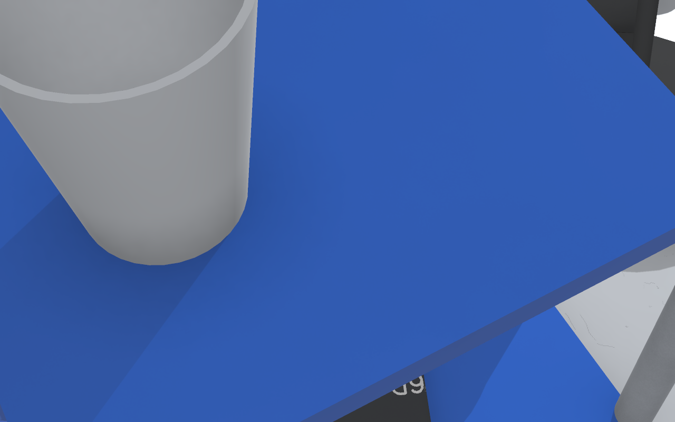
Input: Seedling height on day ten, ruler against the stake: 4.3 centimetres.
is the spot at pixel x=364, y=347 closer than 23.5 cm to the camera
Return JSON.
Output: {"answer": false}
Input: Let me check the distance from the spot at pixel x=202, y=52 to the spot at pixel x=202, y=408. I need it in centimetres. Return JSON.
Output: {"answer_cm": 12.4}
